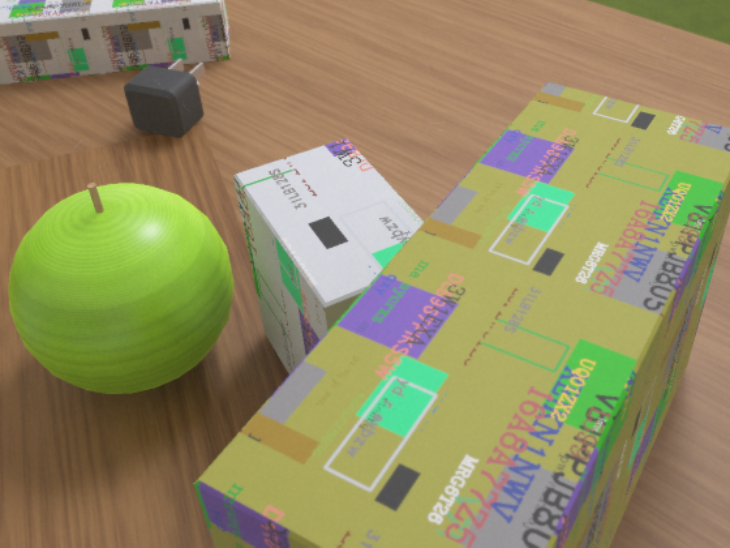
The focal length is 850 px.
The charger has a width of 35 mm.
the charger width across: 35 mm
